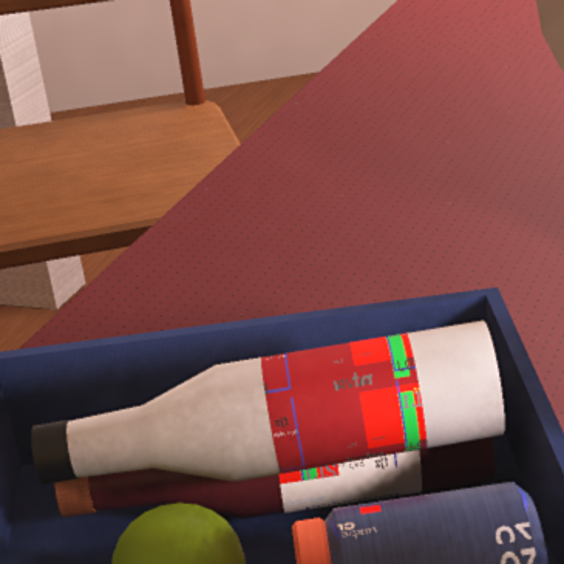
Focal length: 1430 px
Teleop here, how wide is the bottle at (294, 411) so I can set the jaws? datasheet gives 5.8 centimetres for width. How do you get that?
Actual size ≈ 5.8 cm (as stated)
There's nothing to calculate: the width is 5.8 cm.
